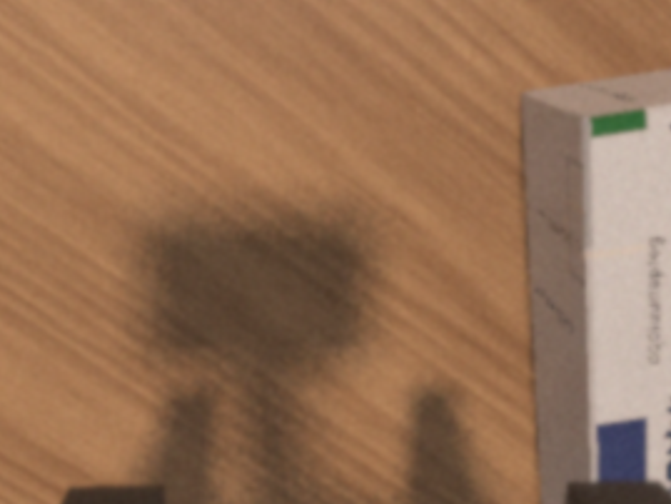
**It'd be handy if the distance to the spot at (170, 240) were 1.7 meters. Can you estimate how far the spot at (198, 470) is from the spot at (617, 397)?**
0.089 meters

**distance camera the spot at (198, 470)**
0.192 meters

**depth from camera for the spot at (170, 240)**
0.177 meters

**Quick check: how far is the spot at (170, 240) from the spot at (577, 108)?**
0.079 meters

